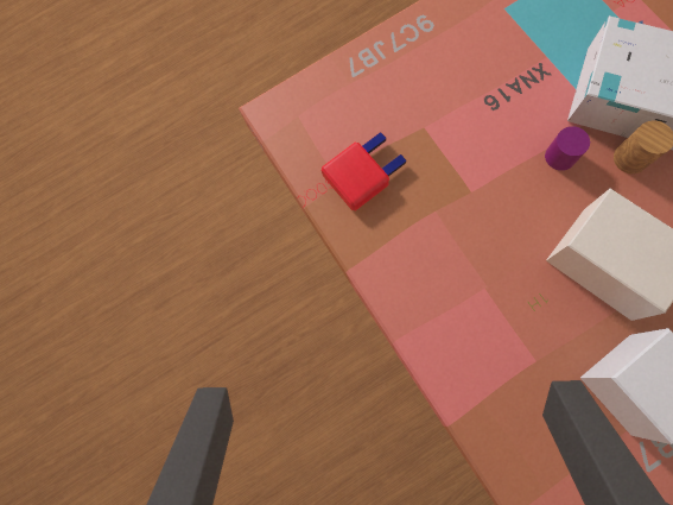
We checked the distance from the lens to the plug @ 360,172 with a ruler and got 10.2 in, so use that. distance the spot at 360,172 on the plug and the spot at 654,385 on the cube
around 6.7 in
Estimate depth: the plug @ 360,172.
10.2 in
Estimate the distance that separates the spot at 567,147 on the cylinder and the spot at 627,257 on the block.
around 2.6 in
